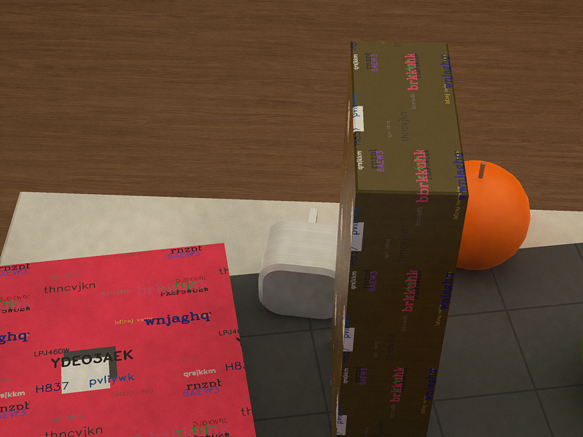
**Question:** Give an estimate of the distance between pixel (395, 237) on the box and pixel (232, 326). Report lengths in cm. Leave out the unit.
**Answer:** 17.1

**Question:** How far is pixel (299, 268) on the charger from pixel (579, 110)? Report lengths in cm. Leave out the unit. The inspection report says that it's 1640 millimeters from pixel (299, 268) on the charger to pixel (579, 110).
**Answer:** 164

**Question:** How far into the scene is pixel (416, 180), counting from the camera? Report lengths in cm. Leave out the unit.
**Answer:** 39.2

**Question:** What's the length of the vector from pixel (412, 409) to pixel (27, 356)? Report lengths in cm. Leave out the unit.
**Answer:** 19

